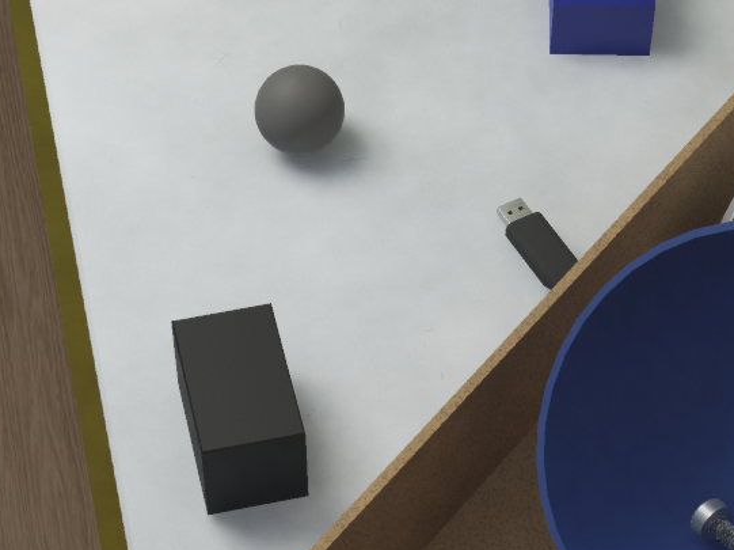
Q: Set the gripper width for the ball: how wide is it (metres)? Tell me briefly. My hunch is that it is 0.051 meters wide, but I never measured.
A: It's about 0.038 meters across.
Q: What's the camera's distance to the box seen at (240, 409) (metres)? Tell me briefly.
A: 0.928 meters.
